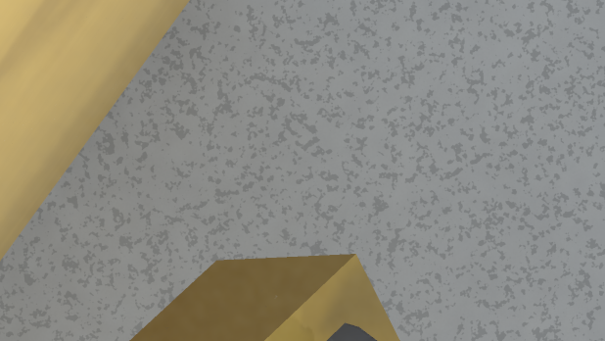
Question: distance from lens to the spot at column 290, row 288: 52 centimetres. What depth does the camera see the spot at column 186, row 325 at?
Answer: Around 52.4 centimetres.

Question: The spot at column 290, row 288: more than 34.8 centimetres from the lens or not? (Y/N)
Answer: Y.

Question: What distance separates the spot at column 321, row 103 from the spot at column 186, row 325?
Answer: Around 75.9 centimetres.

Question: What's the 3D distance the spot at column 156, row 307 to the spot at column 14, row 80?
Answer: Around 67.4 centimetres.

